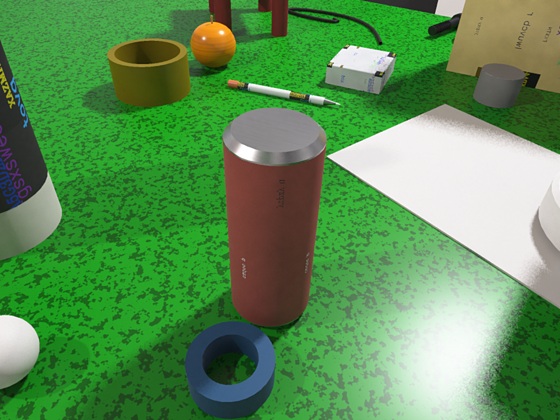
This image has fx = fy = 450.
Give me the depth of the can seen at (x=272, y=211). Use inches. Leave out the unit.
8.9
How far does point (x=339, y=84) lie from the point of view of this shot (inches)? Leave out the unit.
22.9
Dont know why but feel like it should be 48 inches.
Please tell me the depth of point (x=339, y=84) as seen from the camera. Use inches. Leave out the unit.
22.9
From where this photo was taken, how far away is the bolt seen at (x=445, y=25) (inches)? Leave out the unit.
29.2
